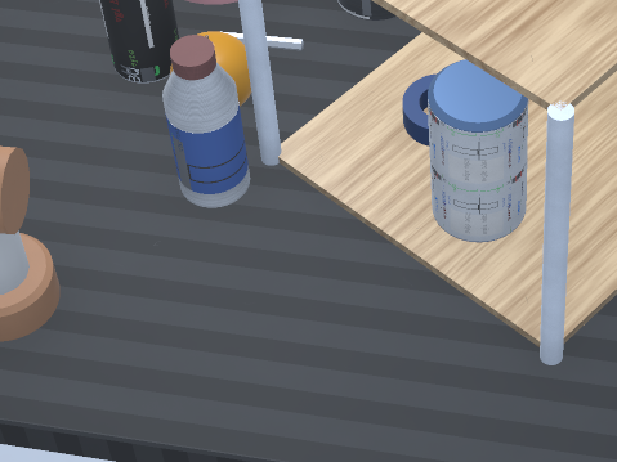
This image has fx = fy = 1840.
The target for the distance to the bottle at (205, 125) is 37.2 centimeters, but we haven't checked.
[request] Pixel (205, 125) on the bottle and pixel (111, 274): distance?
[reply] About 12.7 centimeters
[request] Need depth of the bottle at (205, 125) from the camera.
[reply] About 125.5 centimeters
